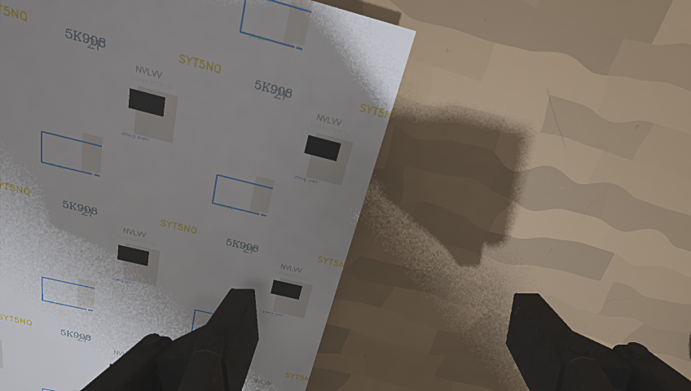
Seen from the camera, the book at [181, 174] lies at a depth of 13.9 cm.
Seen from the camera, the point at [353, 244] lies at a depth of 16.1 cm.
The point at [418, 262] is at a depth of 16.4 cm.
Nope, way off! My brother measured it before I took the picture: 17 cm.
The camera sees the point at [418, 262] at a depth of 17 cm.
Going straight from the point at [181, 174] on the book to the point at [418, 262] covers 9.8 cm.
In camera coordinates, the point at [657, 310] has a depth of 17.9 cm.
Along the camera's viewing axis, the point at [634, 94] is 14.5 cm out.
